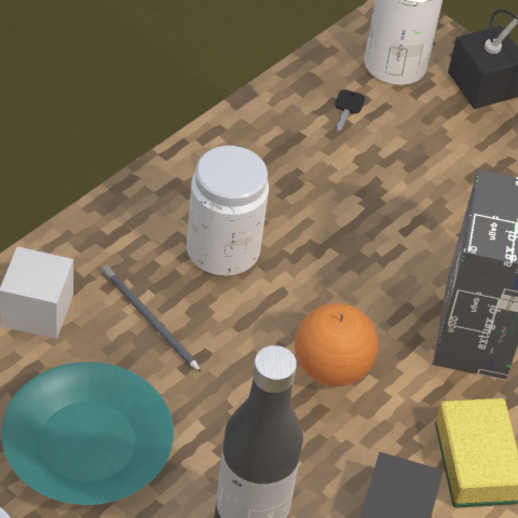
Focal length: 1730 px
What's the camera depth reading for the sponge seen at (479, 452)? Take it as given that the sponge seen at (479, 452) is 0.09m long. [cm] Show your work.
Real span = 9.0 cm (given)
Edges: (468, 400), (491, 506)
Span in pixels = √((491 - 468)² + (506 - 400)²) = 108 px
Depth = focal length · real span / span in pixels = 1730 · 9.0 / 108 = 144.2 cm
